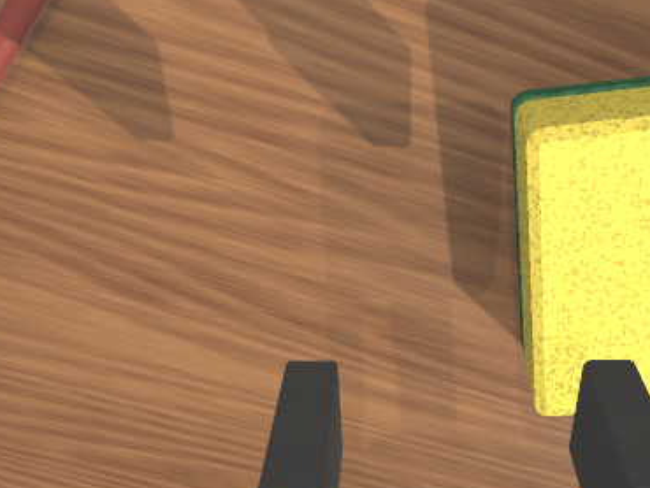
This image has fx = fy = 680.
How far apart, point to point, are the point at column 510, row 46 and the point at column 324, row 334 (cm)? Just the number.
8.3
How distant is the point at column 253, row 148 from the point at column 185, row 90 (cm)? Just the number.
1.8
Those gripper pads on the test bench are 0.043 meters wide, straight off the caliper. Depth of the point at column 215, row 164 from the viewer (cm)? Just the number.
15.3
